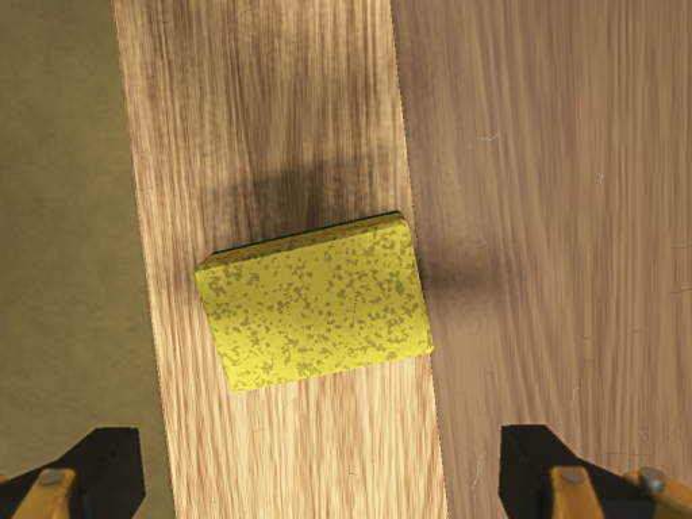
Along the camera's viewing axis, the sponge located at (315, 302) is 219 mm out.
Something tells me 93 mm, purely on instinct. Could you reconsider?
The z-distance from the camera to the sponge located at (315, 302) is 219 mm.
